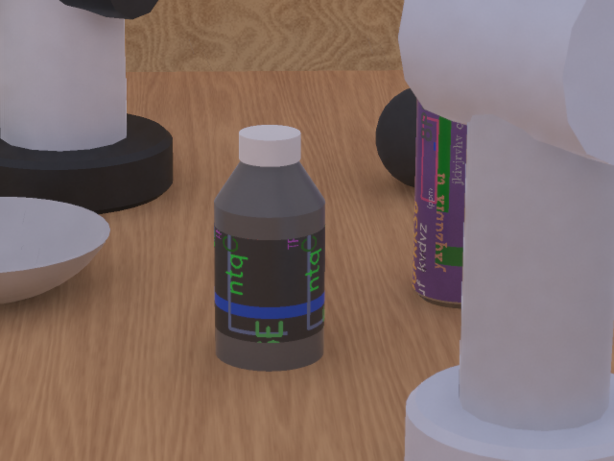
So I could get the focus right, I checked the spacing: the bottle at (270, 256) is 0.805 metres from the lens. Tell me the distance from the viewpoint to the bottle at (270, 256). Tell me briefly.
The camera depth at the bottle at (270, 256) is 0.805 metres.

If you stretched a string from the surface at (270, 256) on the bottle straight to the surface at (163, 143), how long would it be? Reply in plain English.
Straight-line distance, the surface at (270, 256) on the bottle to the surface at (163, 143): 0.265 metres.

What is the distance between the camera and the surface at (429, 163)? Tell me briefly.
The surface at (429, 163) is at a depth of 0.879 metres.

